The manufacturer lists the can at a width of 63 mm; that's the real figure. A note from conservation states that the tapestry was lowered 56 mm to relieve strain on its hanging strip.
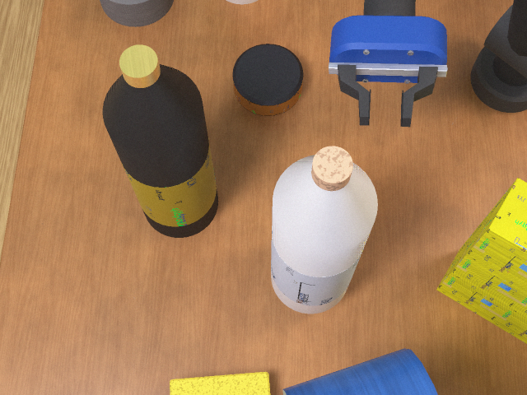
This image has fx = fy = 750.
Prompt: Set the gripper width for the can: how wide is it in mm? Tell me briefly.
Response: 63 mm, as you mentioned.

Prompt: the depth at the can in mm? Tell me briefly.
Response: It's 686 mm away.

